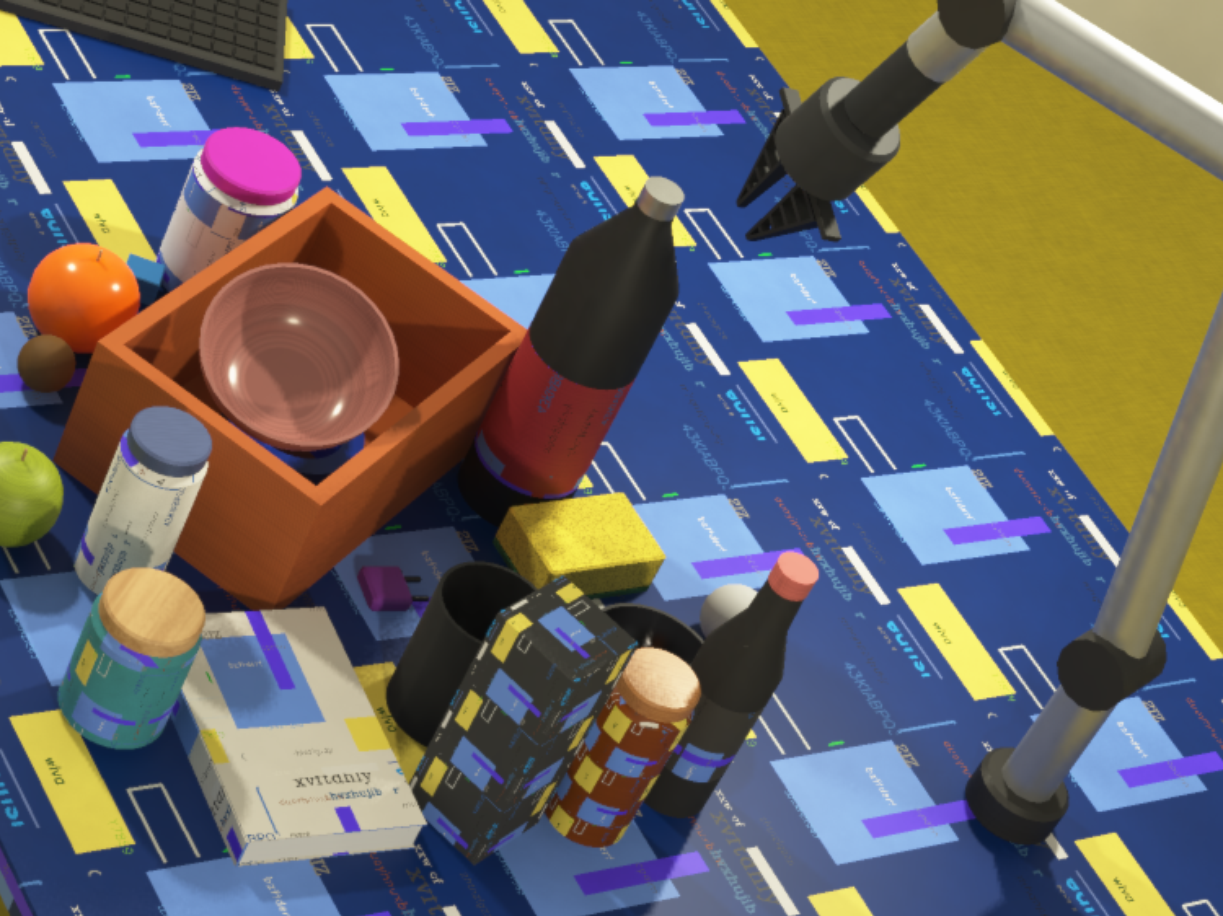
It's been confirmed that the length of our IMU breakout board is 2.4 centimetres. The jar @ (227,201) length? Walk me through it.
Distance from the camera: about 256.9 cm
Opposite edges: (168, 228), (287, 148)
Size in the image = sqrt((287 - 168)^2 + (228 - 148)^2) = 143 px
Focal length: about 3350 px
Real size = distance from the camera * size in the image / focal length = 256.9 * 143 / 3350 = 11.0 cm
